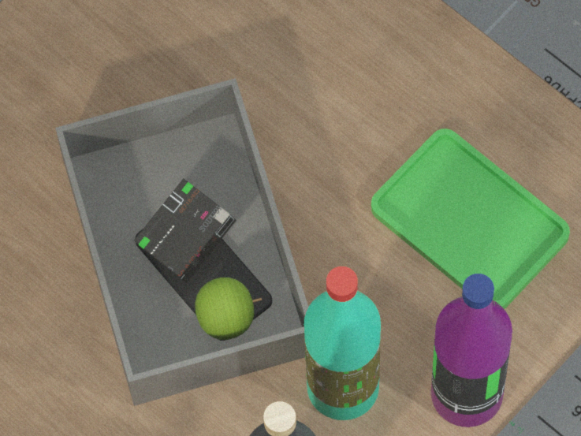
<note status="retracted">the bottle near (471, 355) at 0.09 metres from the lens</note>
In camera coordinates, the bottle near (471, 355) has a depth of 2.82 metres.
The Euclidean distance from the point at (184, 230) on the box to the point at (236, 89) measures 0.16 metres.
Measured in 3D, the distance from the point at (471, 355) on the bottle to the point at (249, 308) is 0.28 metres.
